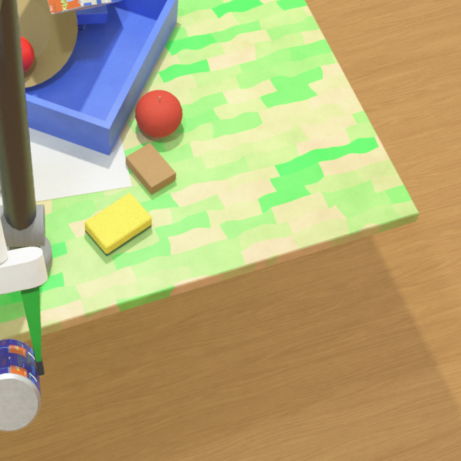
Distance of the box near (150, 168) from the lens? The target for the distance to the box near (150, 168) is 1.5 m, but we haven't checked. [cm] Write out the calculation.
Physical span ≈ 7.6 cm
Endpoints: (136, 151), (165, 186)
Span in pixels = sqrt((165 - 136)^2 + (186 - 151)^2) = 45 px
Focal length ≈ 1160 px
Depth = focal length * physical span / span in pixels = 1160 * 7.6 / 45 = 195.9 cm
